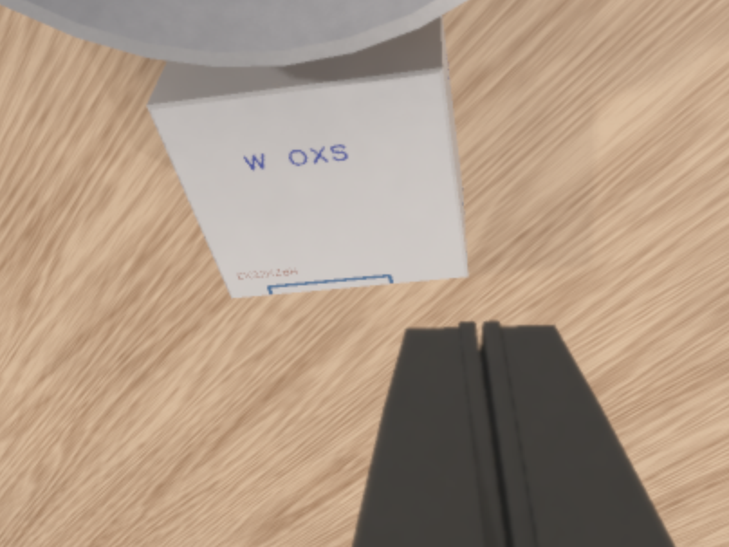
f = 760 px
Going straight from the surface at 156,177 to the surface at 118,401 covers 4.8 inches.
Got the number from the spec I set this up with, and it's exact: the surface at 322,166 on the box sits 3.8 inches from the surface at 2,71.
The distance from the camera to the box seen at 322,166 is 6.9 inches.
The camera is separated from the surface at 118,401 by 12.3 inches.
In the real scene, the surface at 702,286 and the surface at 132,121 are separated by 7.3 inches, point to point.
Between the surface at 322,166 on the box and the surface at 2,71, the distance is 3.8 inches.
